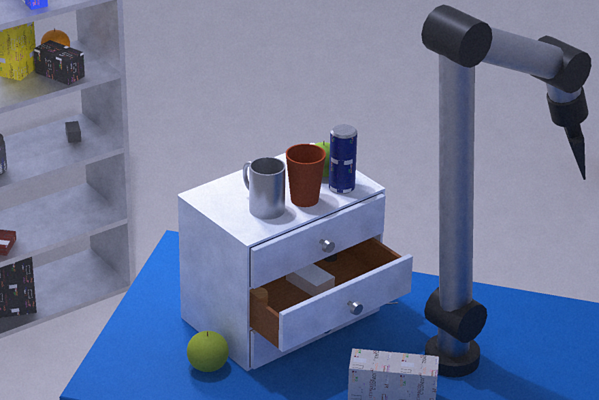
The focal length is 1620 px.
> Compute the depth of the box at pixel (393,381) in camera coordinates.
Around 10.1 feet
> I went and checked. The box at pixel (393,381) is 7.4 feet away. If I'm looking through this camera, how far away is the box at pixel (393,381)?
7.4 feet
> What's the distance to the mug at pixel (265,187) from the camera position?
Around 7.4 feet
